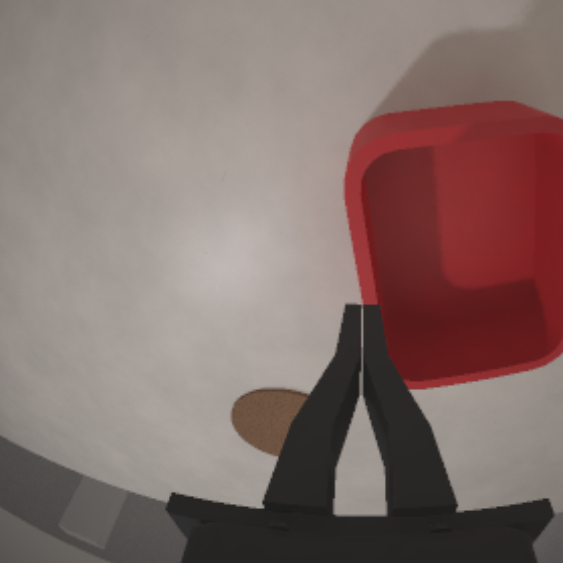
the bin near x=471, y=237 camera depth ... 23.6 cm
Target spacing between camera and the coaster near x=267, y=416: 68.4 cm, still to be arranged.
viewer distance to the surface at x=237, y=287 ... 29.3 cm
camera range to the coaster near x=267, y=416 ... 35.9 cm
